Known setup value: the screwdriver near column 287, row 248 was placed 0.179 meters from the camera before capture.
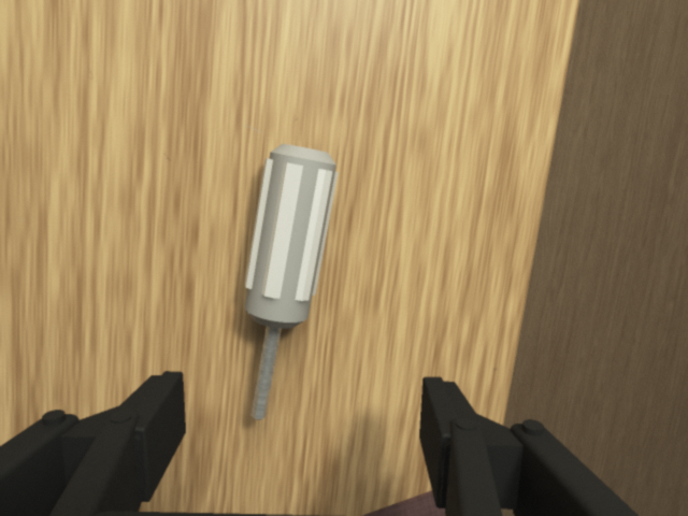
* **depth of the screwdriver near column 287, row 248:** 0.179 meters
